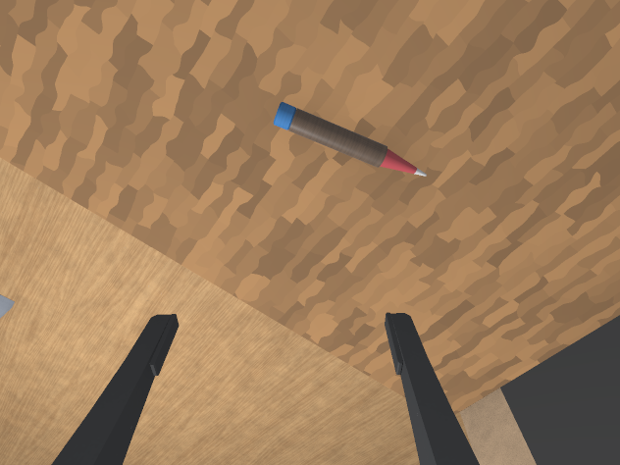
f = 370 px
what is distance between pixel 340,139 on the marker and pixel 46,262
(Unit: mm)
Approx. 1280 millimetres.

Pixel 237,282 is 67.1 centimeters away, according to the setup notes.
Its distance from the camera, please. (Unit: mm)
671 millimetres.

